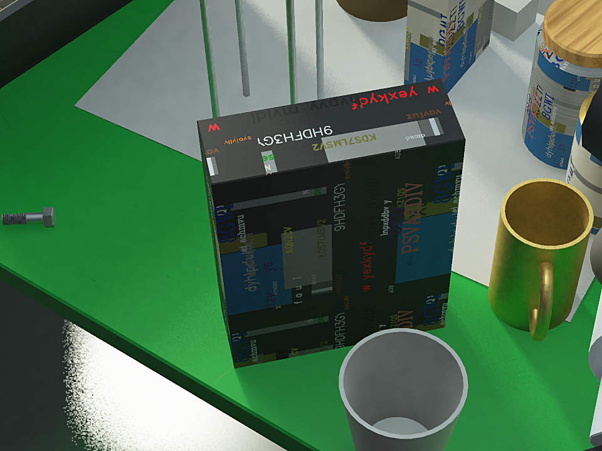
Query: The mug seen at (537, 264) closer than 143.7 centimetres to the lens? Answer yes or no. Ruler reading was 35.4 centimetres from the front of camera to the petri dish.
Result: yes
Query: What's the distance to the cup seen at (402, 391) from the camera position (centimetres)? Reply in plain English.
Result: That's 91.7 centimetres.
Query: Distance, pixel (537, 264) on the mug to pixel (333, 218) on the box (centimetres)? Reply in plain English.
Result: I get 16.5 centimetres.
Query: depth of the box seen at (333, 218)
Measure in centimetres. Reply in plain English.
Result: Approximately 85.4 centimetres.
